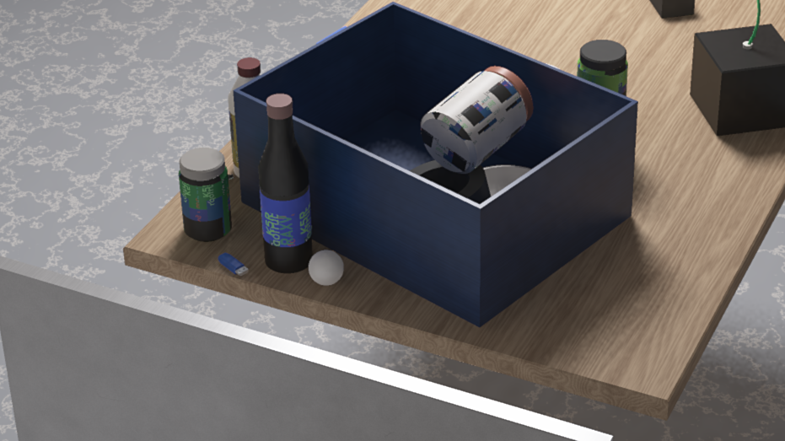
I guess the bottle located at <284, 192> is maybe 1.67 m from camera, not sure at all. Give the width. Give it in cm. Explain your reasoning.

Distance ≈ 228.1 cm
Opposite edges: (260, 184), (308, 182)
Apparent span = √((308 - 260)² + (184 - 182)²) = 48 px
Focal length ≈ 1910 px
Actual span = distance × apparent span / focal length = 228.1 × 48 / 1910 = 5.7 cm
